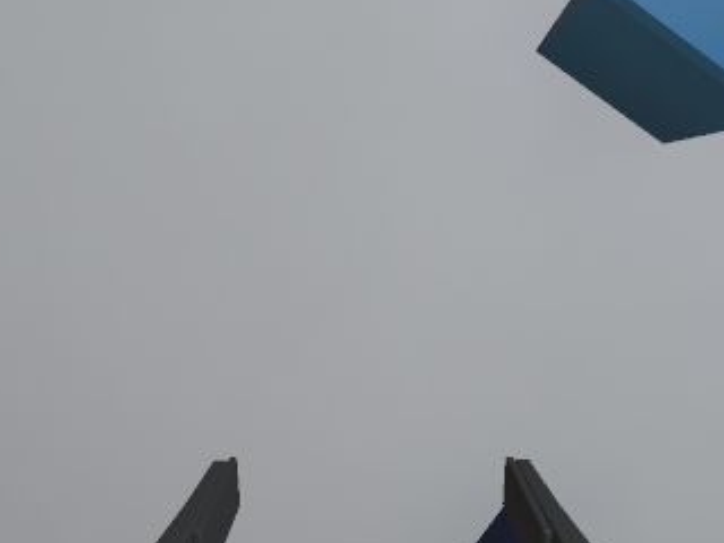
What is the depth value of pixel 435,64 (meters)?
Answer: approx. 0.152 metres
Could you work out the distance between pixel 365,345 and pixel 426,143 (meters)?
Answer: approx. 0.063 metres
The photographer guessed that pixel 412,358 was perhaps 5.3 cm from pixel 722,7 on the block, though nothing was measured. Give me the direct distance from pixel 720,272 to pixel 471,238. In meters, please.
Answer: approx. 0.075 metres
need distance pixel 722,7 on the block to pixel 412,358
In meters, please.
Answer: approx. 0.111 metres
